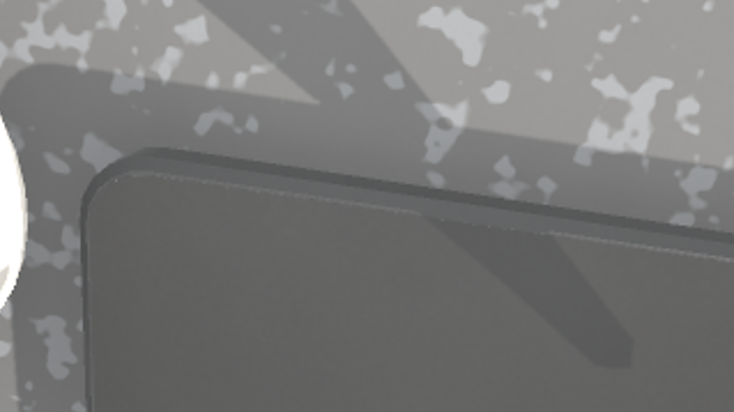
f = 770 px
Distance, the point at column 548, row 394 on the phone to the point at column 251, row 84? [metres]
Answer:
0.058m
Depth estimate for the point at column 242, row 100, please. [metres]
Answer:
0.105m
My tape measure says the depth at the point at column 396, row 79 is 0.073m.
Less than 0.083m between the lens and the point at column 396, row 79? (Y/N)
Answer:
Y
